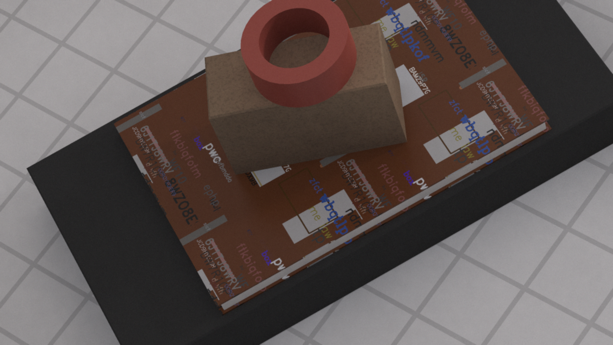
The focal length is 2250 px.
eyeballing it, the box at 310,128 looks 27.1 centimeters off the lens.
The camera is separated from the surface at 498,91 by 103.4 centimeters.
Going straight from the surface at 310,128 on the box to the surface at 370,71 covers 4.1 centimeters.
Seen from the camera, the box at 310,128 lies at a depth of 101.5 centimeters.
